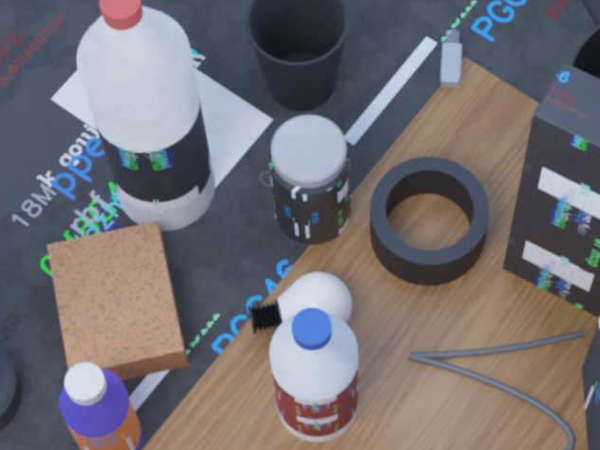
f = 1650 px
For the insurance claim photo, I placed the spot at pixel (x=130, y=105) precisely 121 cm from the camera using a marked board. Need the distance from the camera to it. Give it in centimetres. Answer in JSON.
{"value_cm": 121}
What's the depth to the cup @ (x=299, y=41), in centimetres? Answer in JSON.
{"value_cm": 146.4}
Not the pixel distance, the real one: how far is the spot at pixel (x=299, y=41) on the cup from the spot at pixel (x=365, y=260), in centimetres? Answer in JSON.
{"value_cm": 21.3}
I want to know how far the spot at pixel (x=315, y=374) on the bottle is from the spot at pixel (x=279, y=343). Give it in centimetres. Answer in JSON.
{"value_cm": 3.7}
